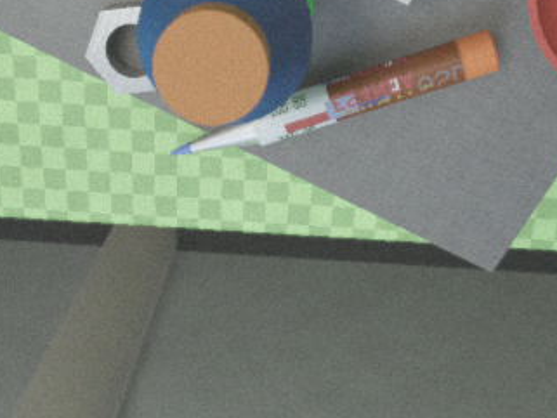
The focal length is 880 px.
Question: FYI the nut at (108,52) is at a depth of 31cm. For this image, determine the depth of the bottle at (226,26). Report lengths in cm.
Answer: 20.3

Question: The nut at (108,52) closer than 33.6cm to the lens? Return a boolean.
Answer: true

